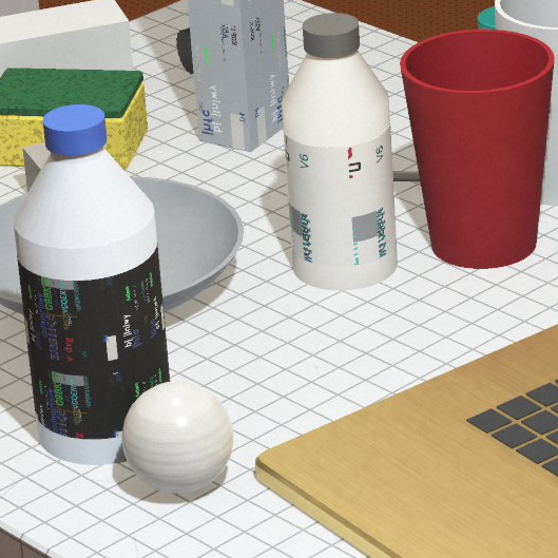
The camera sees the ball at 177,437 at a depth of 1.47m.
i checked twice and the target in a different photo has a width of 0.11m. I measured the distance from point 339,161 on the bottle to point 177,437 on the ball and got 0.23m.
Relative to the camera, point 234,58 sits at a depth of 1.79m.
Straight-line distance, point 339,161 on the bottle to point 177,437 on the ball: 0.23m.
